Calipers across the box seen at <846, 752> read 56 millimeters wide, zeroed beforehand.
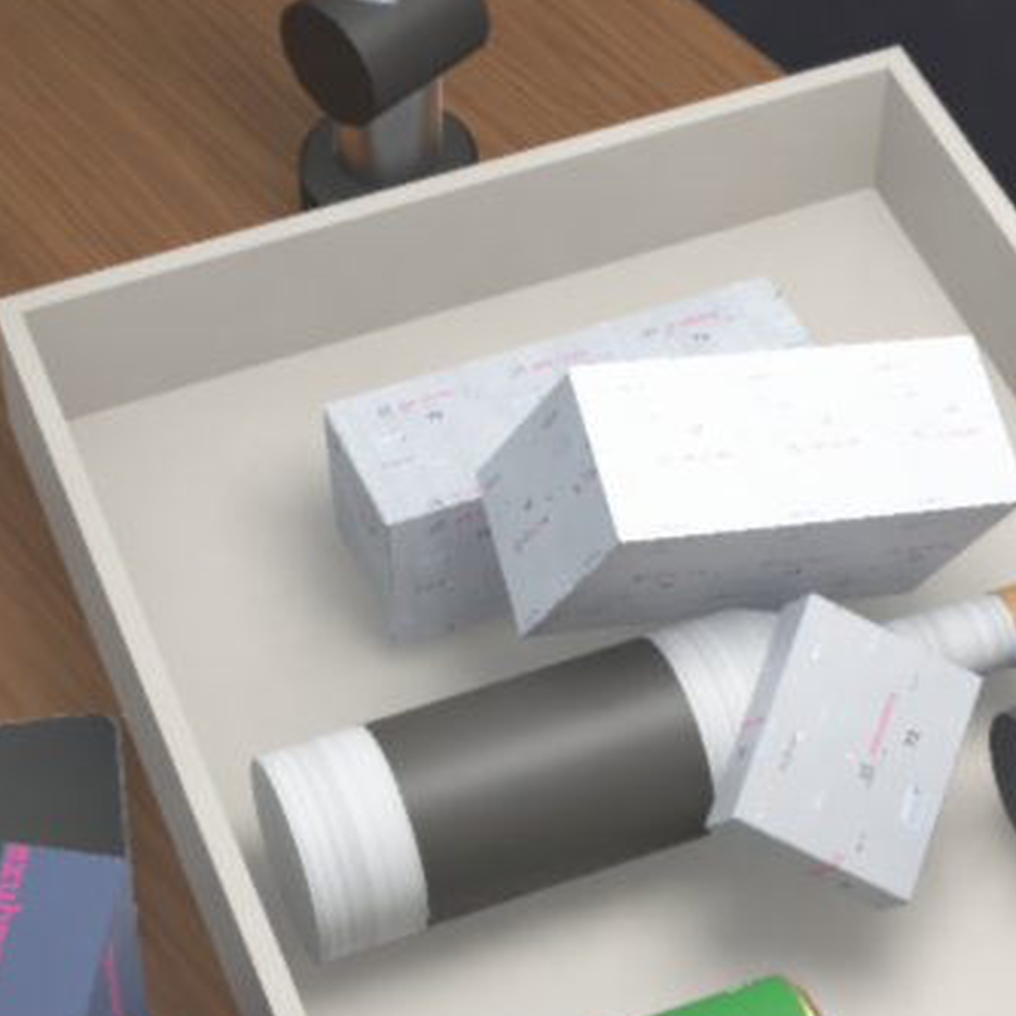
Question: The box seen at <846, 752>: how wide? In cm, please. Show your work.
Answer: Actual size = 5.6 cm (given)
There's nothing to calculate: the width is 5.6 cm.
